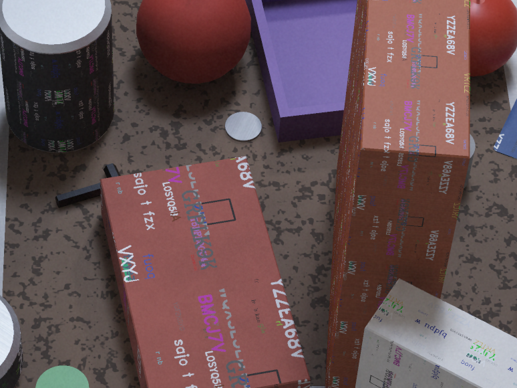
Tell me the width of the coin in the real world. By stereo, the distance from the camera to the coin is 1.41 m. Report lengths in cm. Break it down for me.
Depth ~ 141.0 cm (your figure)
Edge pixels: (225, 127), (261, 127)
Size in the image = 261 - 225 = 36 px
Focal length ~ 1920 px
Physical size = depth * size in the image / focal length = 141.0 * 36 / 1920 = 2.6 cm
